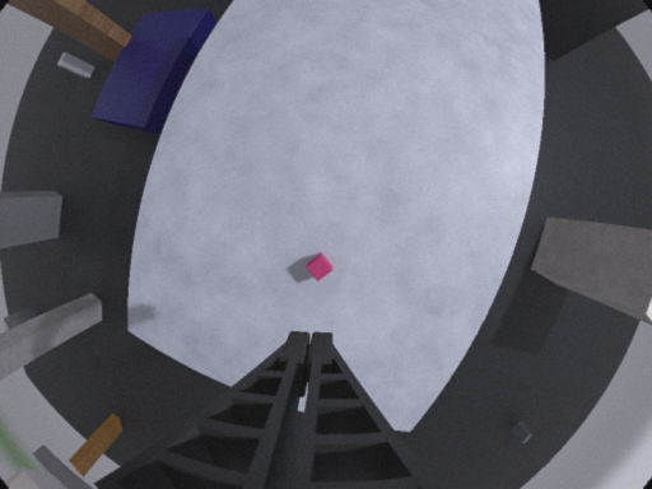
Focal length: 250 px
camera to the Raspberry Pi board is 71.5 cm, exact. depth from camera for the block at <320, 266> around 29 cm
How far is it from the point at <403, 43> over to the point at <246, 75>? around 22.8 cm
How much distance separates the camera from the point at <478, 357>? around 126.9 cm
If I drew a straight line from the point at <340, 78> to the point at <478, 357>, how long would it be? around 166.4 cm
